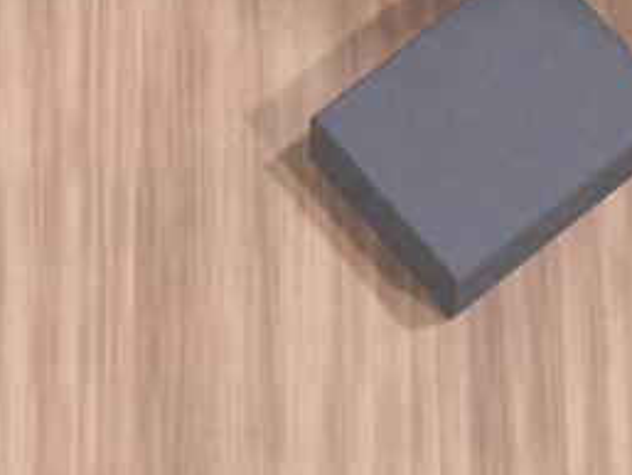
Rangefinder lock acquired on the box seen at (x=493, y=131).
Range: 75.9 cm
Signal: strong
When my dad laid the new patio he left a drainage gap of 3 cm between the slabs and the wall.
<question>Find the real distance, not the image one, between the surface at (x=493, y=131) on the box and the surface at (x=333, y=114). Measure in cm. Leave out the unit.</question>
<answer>3.7</answer>
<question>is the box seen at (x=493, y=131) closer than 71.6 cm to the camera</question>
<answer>nope</answer>
